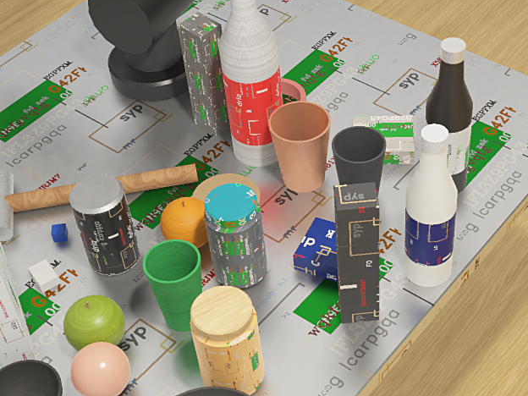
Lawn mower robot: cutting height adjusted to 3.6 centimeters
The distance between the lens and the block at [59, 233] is 133 centimeters.
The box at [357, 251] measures 5 centimeters across.
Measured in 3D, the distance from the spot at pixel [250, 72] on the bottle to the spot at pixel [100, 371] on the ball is 43 centimeters.
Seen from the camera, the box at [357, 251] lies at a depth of 114 centimeters.
